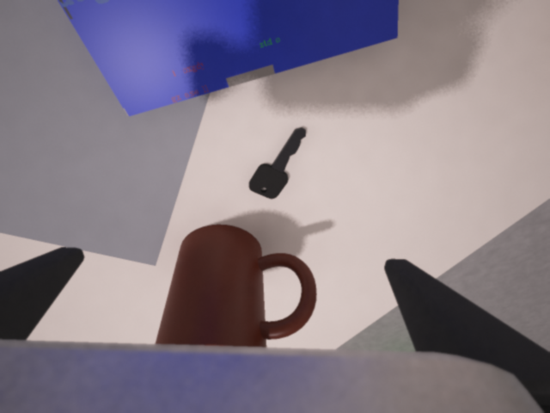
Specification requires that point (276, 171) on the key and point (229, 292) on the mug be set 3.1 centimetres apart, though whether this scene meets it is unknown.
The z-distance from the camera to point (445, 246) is 24 centimetres.
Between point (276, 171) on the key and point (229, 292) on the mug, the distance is 7.8 centimetres.
